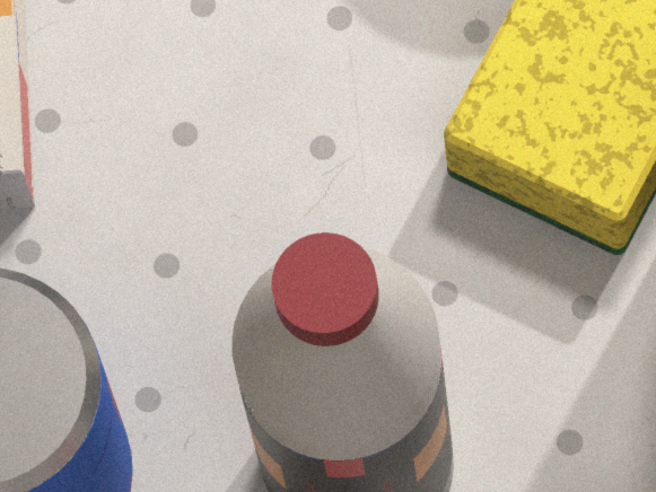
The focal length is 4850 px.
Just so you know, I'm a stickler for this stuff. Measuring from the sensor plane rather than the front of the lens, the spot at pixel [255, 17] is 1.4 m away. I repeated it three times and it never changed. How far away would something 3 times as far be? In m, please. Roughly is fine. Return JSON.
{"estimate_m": 4.2}
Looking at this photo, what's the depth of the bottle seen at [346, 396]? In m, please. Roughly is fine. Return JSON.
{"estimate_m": 1.2}
